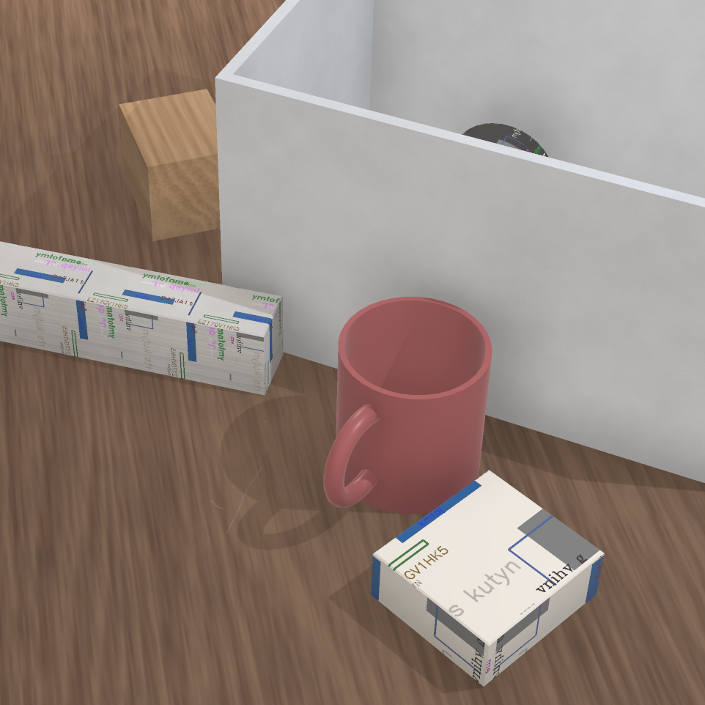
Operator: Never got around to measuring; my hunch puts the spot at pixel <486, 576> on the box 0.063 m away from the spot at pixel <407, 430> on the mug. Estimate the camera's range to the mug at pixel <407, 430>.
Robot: 0.811 m
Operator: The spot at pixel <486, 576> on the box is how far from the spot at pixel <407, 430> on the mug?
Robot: 0.081 m
